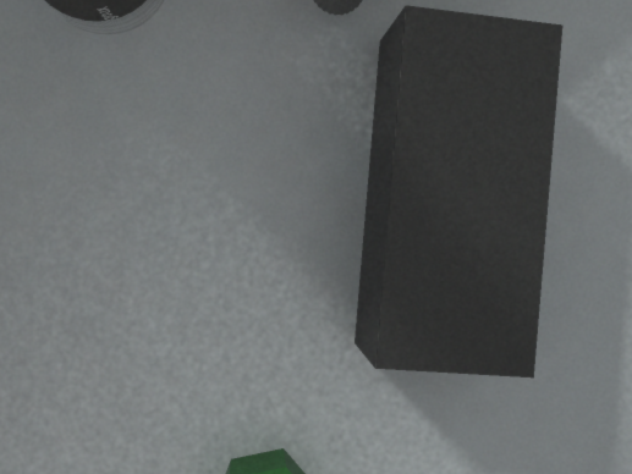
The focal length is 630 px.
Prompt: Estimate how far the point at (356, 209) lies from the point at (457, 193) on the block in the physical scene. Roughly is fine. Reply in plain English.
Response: Straight-line distance, the point at (457, 193) on the block to the point at (356, 209): 2 inches.

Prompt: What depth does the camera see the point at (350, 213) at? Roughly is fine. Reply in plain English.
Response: The scene depth at the point at (350, 213) is 9 inches.

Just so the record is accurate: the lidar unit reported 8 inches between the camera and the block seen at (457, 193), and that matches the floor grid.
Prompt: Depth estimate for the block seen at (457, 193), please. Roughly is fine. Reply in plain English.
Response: The block seen at (457, 193) is at a depth of 8 inches.

